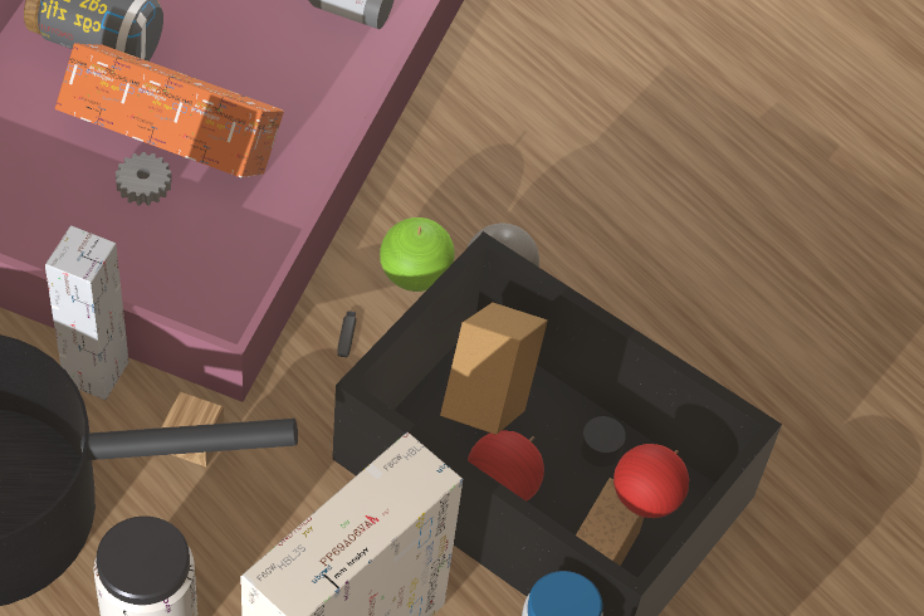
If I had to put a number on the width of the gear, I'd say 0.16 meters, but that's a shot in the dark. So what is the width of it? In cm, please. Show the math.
Distance from the camera ≈ 197.3 cm
Edges: (116, 179), (171, 179)
Span in the image = 171 - 116 = 55 px
Focal length ≈ 2150 px
True span = distance from the camera * span in the image / focal length = 197.3 * 55 / 2150 = 5.0 cm
